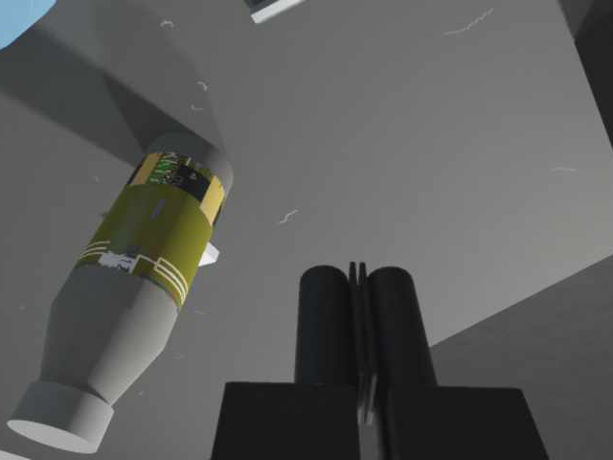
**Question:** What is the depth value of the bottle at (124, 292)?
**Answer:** 17.5 centimeters

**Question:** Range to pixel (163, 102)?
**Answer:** 22 centimeters

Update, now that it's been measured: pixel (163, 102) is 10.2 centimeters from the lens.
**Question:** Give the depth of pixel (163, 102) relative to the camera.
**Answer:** 10.2 centimeters

